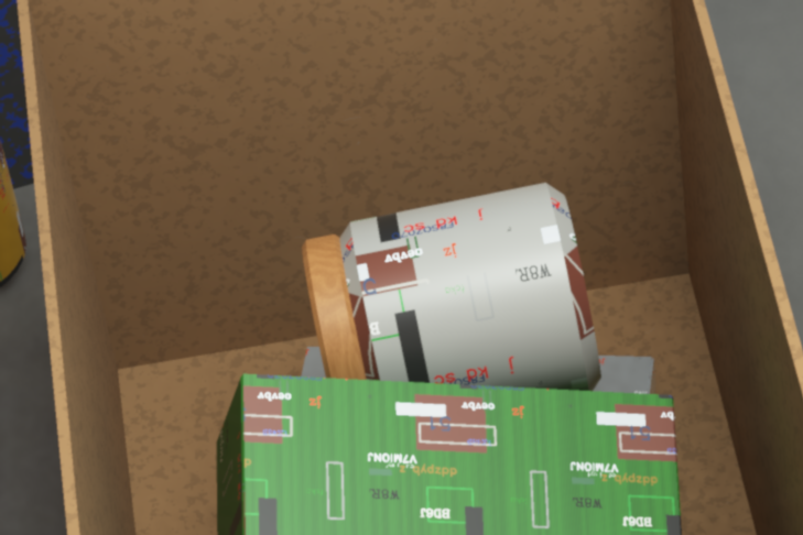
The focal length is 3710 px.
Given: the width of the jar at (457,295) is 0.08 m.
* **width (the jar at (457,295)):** 0.08 m.
